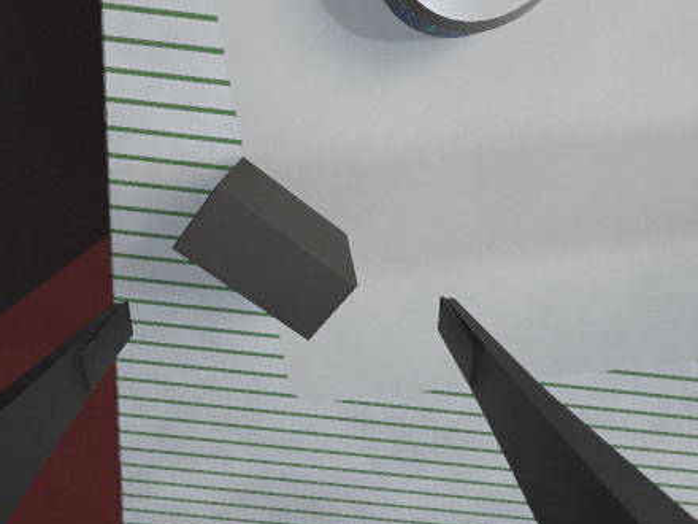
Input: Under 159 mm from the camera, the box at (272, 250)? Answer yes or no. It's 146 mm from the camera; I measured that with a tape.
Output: yes
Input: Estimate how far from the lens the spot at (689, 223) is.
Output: 216 mm
